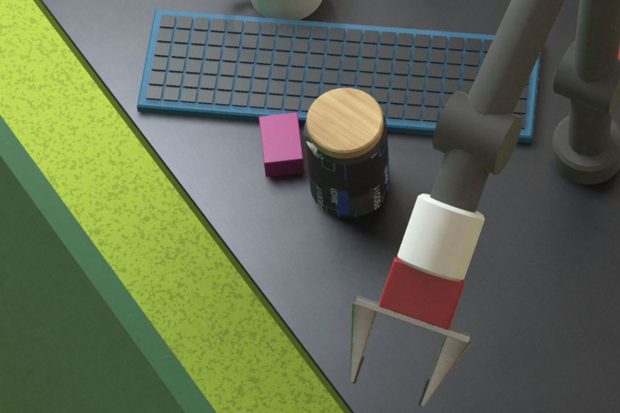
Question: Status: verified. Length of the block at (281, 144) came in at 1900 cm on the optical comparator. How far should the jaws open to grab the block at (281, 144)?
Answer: about 4 cm

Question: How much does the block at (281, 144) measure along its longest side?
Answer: I think there's been a mix-up: it looks like 7 cm, not 1900 cm.

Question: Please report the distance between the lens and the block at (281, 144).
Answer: about 283 cm

